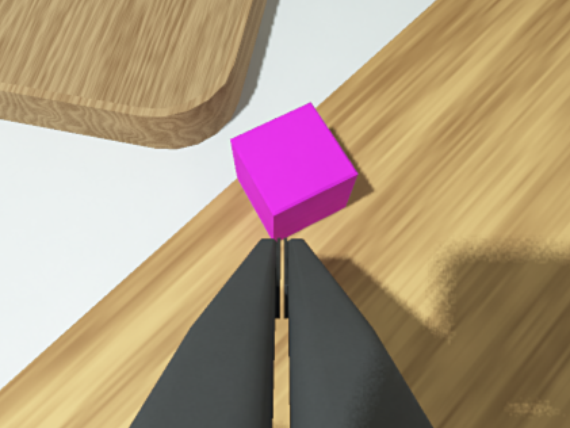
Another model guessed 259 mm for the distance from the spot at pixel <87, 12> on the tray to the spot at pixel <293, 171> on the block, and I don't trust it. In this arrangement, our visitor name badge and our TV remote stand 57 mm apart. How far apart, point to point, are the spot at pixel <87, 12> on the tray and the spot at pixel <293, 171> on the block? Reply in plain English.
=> About 156 mm apart.
